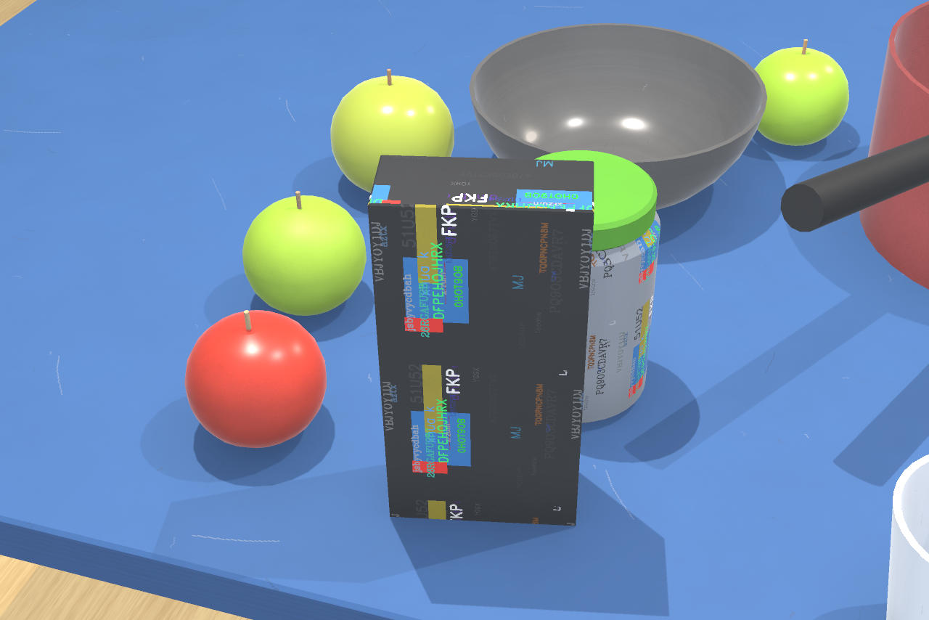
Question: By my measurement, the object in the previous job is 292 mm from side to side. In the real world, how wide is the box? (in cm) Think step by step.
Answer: Distance from the camera ≈ 52.4 cm
Edge pixels: (377, 333), (585, 343)
Size in the image = sqrt((585 - 377)^2 + (343 - 333)^2) = 208 px
Focal length ≈ 1260 px
True size = distance from the camera * size in the image / focal length = 52.4 * 208 / 1260 = 8.7 cm
